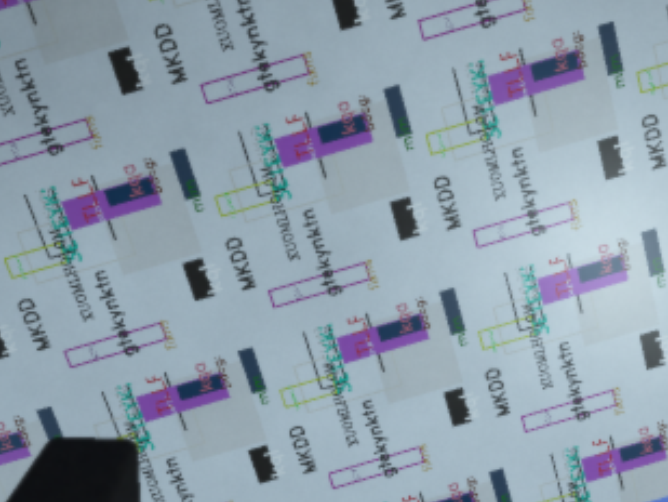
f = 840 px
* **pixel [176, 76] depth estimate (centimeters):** 20.2
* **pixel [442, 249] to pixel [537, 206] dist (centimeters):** 2.7
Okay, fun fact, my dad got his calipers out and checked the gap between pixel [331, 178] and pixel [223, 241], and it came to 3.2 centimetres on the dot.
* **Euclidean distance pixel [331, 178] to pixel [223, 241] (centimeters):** 3.2
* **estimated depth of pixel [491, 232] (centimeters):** 21.8
